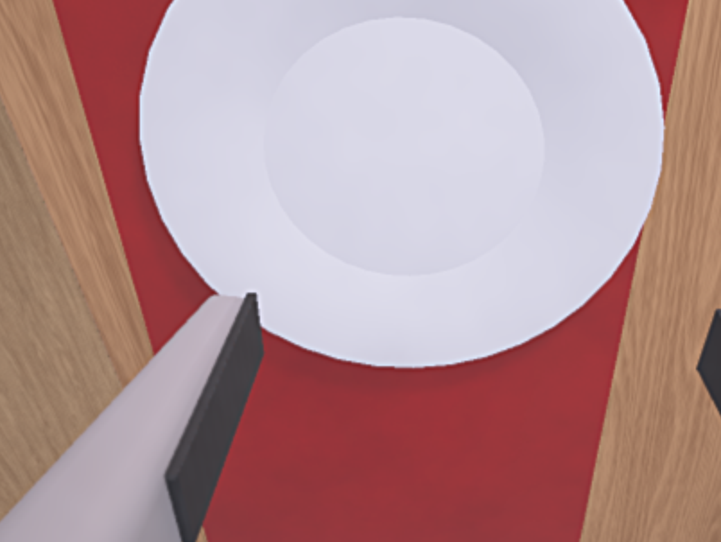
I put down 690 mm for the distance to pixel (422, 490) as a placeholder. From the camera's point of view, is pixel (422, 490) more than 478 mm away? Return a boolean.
false
